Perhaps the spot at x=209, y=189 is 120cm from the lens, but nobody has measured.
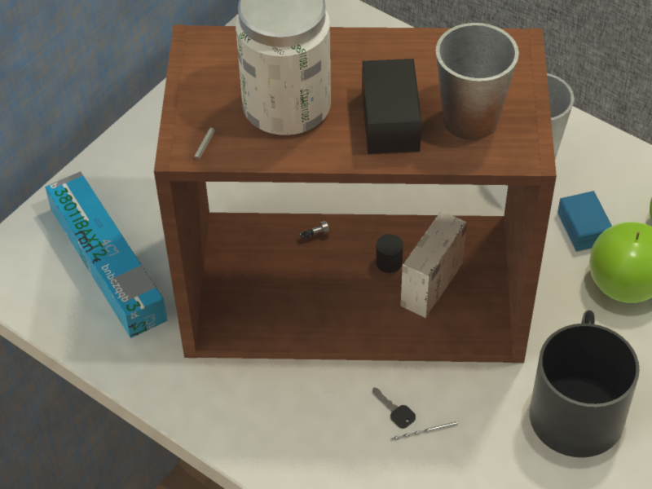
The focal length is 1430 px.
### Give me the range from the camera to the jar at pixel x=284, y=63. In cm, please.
115.2cm

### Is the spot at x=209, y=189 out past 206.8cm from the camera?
No

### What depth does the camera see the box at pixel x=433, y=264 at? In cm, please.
138.8cm

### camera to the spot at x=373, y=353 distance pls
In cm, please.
140.8cm

